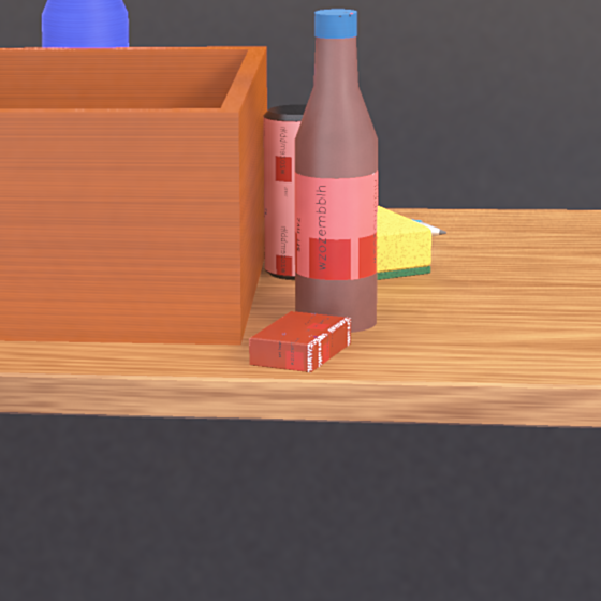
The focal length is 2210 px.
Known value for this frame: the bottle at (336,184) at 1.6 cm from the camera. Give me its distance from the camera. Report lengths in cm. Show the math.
1.6 cm can't be right, so I'll go by the picture.
Real span ≈ 5.9 cm
Edge pixels: (294, 171), (377, 171)
Span in the image = 377 − 294 = 83 px
Distance = focal length × real span / span in the image = 2210 × 5.9 / 83 = 157.1 cm
